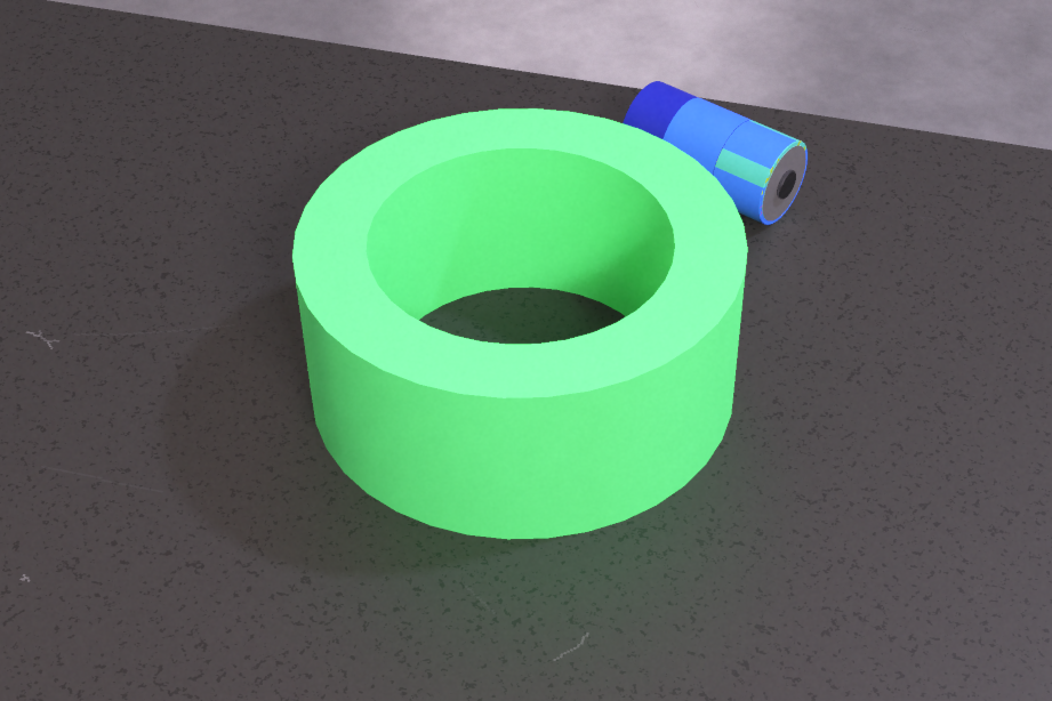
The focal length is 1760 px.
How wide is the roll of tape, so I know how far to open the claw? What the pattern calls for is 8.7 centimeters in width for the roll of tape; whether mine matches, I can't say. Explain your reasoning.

Depth ~ 42.2 cm
Opposite edges: (298, 302), (737, 344)
Size in the image = sqrt((737 - 298)**2 + (344 - 302)**2) = 441 px
True size = depth * size in the image / focal length = 42.2 * 441 / 1760 = 10.6 cm
